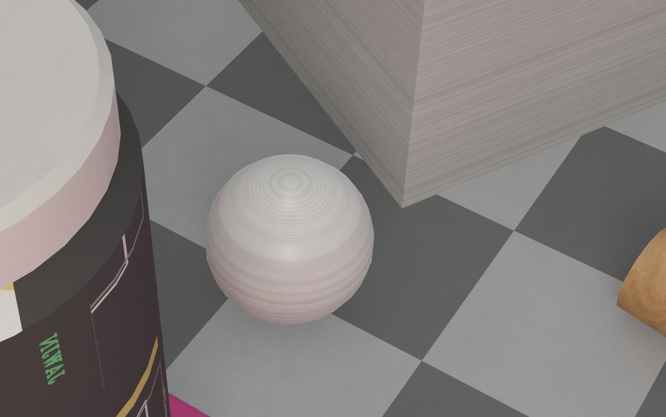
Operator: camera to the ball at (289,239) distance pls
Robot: approximately 12.1 inches
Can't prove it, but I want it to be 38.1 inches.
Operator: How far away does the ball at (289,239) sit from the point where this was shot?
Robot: approximately 12.1 inches
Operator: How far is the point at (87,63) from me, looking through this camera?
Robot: approximately 7.7 inches
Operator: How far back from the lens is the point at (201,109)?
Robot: approximately 15.3 inches
